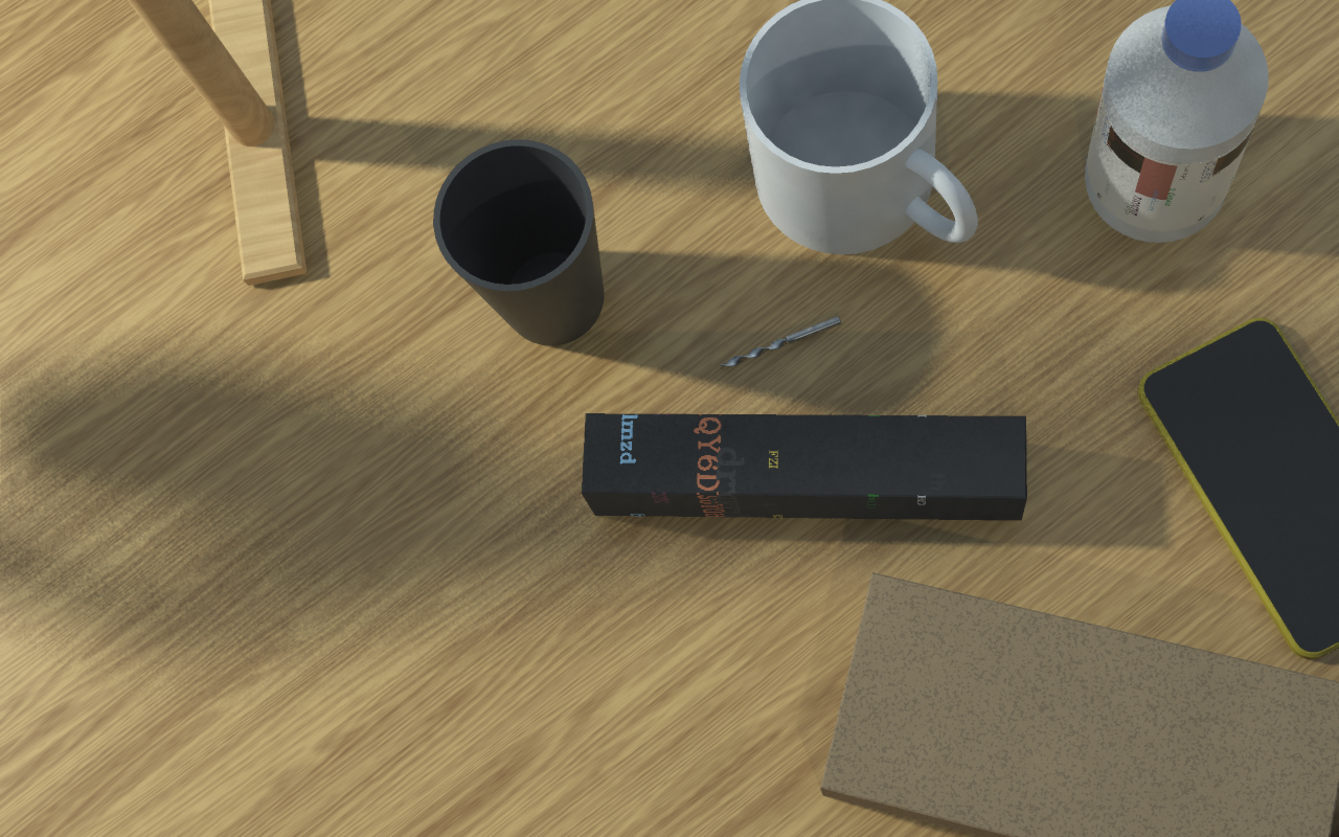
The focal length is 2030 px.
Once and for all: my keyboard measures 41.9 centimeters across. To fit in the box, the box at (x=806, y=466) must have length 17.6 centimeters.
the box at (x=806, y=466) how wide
4.9 centimeters.
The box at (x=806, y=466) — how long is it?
19.7 centimeters.
